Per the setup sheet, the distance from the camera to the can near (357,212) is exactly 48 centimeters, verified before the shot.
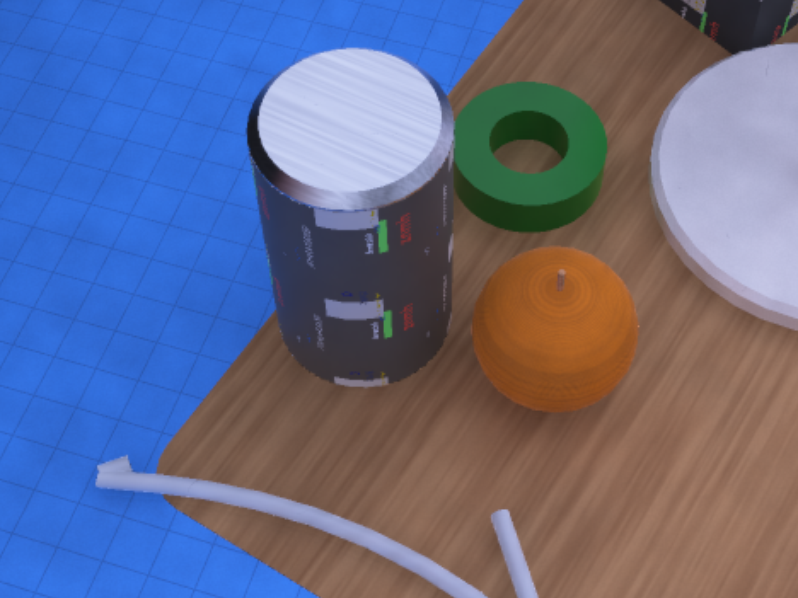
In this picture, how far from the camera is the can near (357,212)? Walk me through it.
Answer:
Distance from the camera ≈ 48.0 cm (from the question)
Answer: 48.0 cm
